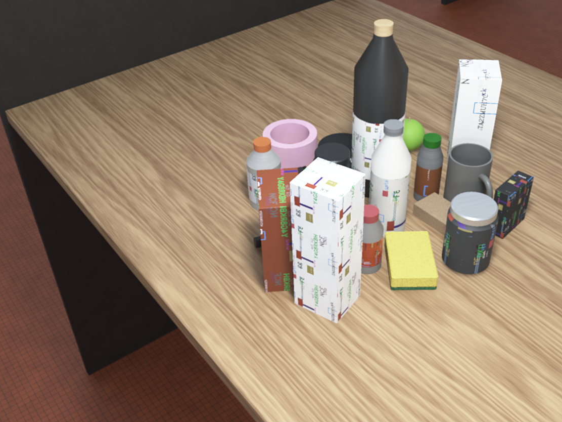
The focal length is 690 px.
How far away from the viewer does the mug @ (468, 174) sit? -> The depth of the mug @ (468, 174) is 113 cm.
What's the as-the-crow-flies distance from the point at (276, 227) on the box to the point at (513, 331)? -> From the point at (276, 227) on the box to the point at (513, 331) it is 37 cm.
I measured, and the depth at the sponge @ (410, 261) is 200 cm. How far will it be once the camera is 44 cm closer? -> Going by the figure you gave, it's 156 cm.
